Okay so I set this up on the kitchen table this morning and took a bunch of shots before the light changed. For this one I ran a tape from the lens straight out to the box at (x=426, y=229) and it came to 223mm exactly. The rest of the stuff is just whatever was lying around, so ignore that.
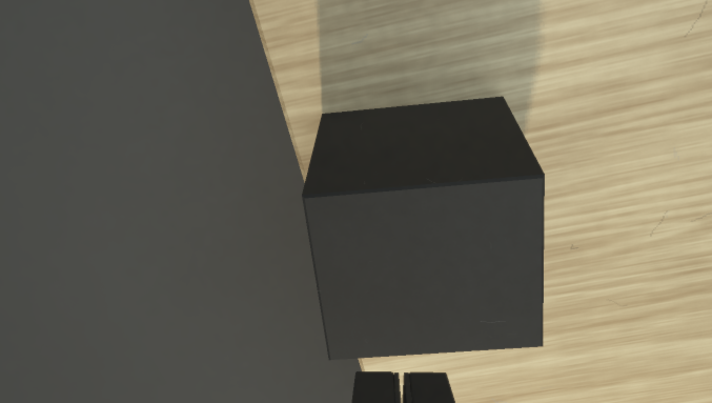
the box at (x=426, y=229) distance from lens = 223mm
